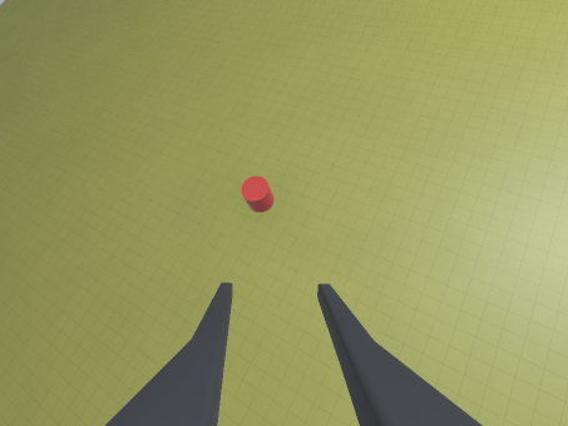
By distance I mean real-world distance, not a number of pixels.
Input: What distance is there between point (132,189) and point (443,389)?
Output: 295 millimeters.
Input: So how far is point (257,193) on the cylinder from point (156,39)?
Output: 288 millimeters.
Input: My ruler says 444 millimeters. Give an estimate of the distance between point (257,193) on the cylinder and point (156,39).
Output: 444 millimeters.
